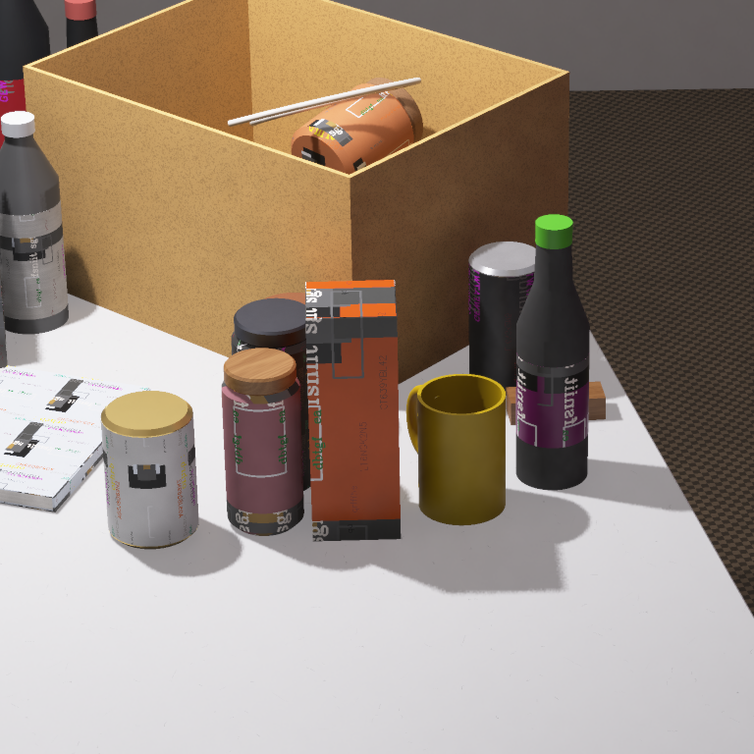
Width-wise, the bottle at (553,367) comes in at 0.06 m.
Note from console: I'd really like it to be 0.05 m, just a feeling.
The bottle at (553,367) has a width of 0.06 m.
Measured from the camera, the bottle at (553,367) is 2.51 m away.
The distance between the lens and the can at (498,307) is 2.67 m.
